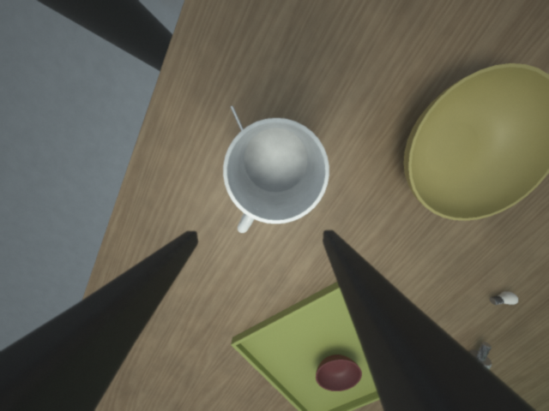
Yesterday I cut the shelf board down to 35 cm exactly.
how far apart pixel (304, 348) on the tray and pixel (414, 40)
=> Looks like 47.7 cm.
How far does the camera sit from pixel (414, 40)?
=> Roughly 22.7 cm from the viewpoint.
